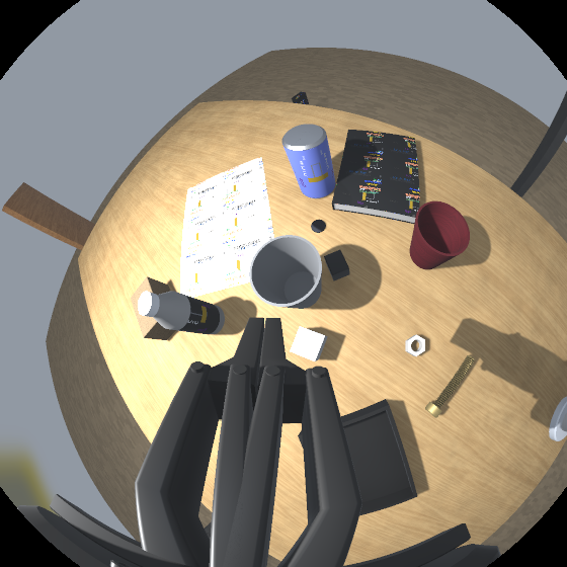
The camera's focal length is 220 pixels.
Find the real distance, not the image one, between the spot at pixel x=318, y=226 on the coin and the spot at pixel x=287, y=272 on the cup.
Roughly 97 millimetres in a straight line.
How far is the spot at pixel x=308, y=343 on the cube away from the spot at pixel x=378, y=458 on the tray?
About 209 millimetres apart.
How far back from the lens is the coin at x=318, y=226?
It's about 345 millimetres away.
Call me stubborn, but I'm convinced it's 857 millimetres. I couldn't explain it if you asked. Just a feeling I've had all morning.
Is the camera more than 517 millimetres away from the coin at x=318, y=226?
no
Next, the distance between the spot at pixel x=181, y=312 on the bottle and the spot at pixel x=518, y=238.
The distance is about 580 millimetres.
